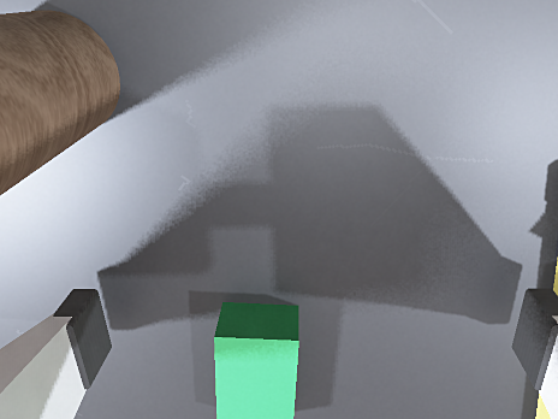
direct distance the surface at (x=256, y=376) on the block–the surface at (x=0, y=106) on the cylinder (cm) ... 8.1
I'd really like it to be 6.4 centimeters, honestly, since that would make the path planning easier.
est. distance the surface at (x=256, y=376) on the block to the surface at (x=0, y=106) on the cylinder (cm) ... 8.1
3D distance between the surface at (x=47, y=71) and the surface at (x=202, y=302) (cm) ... 6.9
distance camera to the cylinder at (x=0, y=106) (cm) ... 6.1
